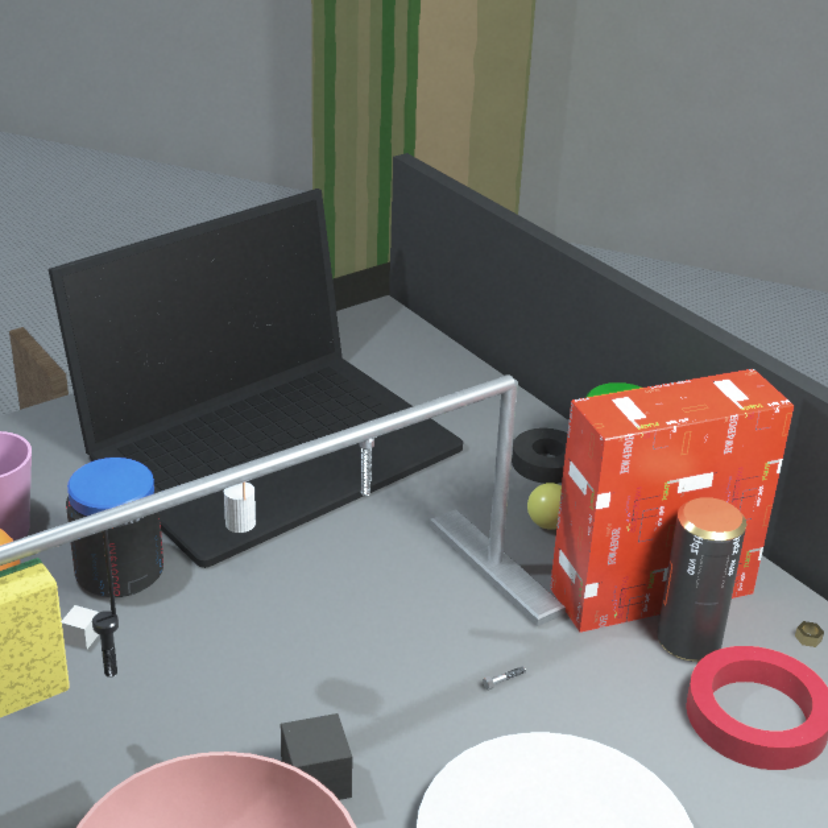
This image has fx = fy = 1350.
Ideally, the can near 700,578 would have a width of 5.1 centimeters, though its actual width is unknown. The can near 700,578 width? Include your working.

Depth: about 107.5 cm
Edge pixels: (667, 573), (733, 585)
Span in the image = sqrt((733 - 667)^2 + (585 - 573)^2) = 67 px
Real span = depth * span in the image / focal length = 107.5 * 67 / 1350 = 5.3 cm
